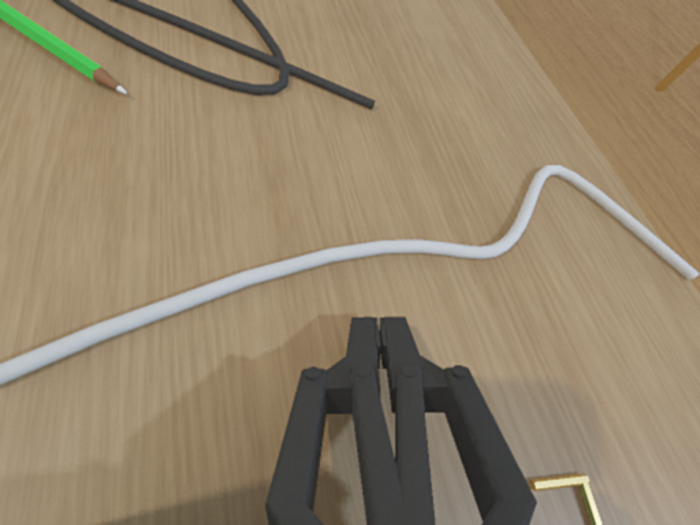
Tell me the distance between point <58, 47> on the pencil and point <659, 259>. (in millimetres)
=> About 331 millimetres apart.
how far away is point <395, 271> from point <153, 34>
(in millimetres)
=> Roughly 192 millimetres.
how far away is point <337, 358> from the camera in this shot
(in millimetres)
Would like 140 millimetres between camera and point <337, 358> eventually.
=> 146 millimetres from the camera.
